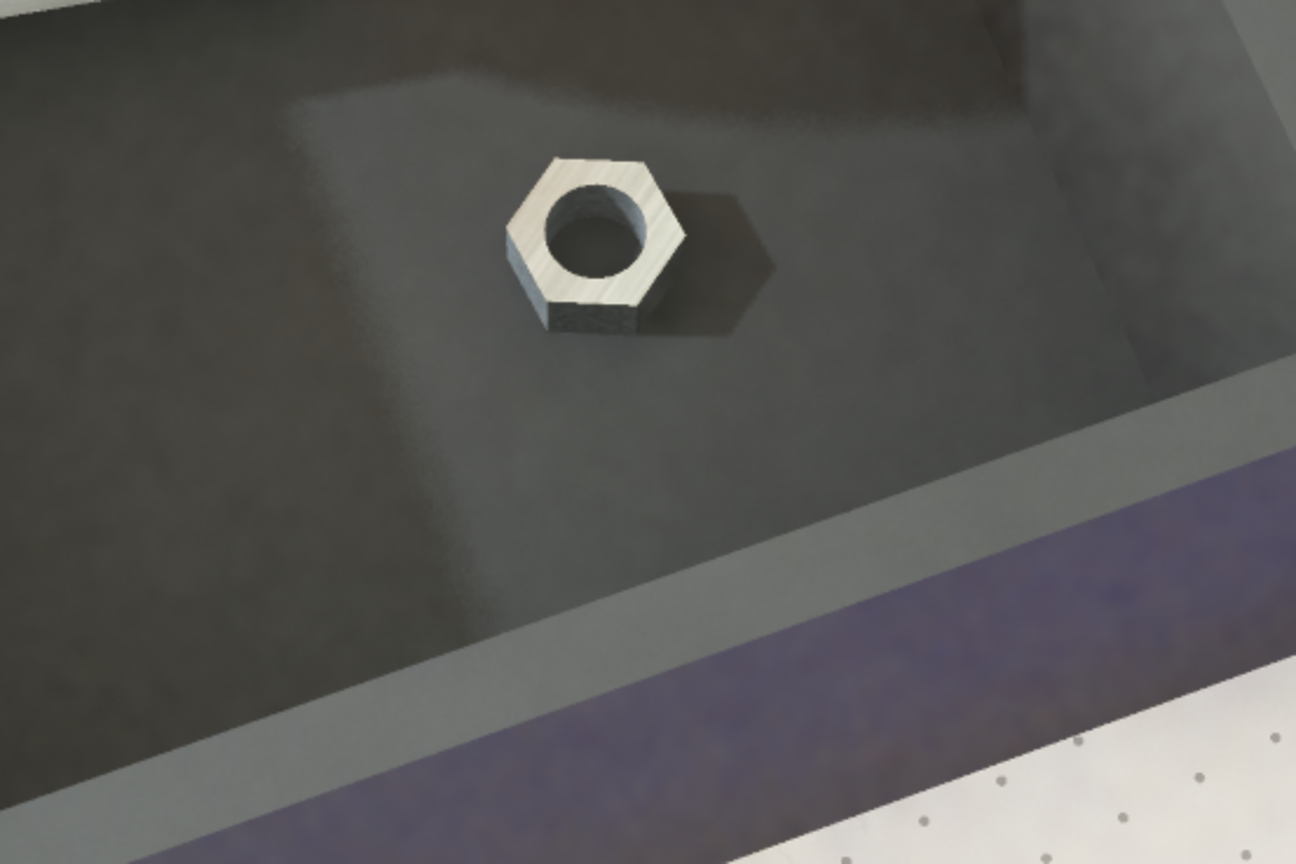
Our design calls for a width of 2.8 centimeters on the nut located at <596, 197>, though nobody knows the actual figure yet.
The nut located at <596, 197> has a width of 2.9 centimeters.
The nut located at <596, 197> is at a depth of 64.4 centimeters.
